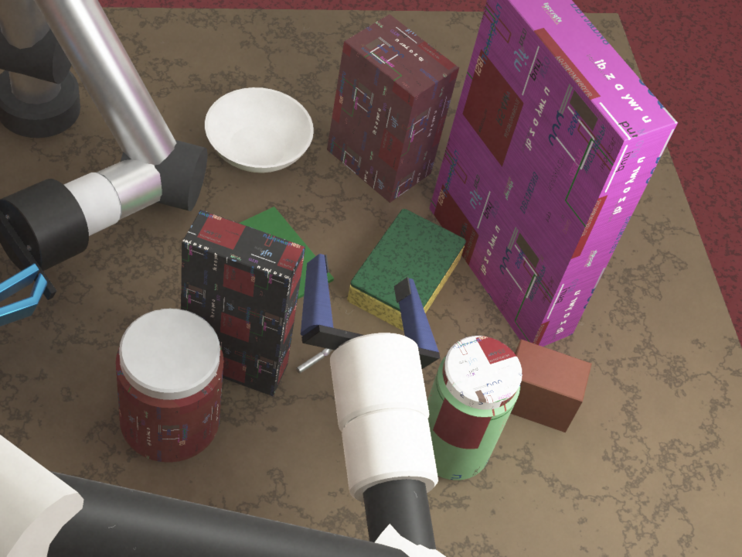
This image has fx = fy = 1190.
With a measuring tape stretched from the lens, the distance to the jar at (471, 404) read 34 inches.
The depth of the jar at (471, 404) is 34 inches.
